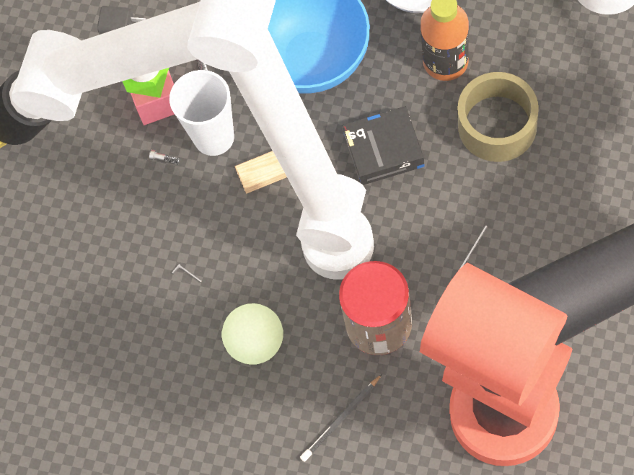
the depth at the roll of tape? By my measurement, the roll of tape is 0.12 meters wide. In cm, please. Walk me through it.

Physical size ≈ 12.0 cm (as stated)
Edges: (458, 117), (537, 117)
Size in the image = 537 − 458 = 79 px
Focal length ≈ 1630 px
Depth = focal length × physical size / size in the image = 1630 × 12.0 / 79 = 247.6 cm
